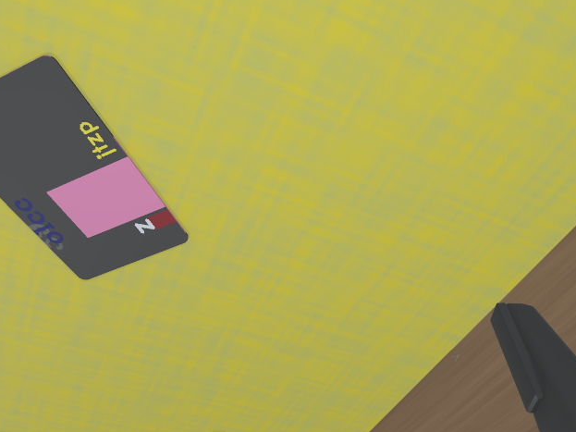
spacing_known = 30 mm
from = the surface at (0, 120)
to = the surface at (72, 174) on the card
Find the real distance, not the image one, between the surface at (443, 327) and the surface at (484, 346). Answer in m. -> 0.033 m
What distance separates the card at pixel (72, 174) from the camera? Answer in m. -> 0.197 m
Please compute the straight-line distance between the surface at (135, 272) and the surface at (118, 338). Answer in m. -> 0.047 m
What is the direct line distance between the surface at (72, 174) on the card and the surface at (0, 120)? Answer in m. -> 0.03 m
